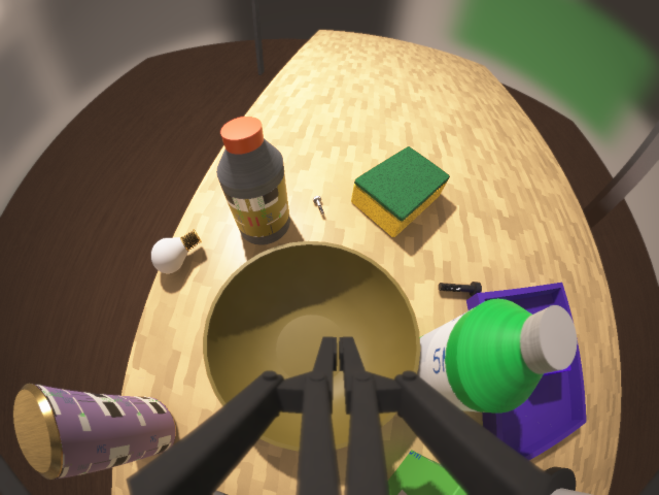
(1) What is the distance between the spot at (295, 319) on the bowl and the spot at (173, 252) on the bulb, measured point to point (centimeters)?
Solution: roughly 12.9 cm
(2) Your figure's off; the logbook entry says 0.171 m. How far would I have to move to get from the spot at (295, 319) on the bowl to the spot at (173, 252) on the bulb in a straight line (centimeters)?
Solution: 17.1 cm
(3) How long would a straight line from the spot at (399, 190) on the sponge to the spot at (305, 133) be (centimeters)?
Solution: roughly 23.5 cm
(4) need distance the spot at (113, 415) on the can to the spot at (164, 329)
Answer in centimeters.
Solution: roughly 14.6 cm
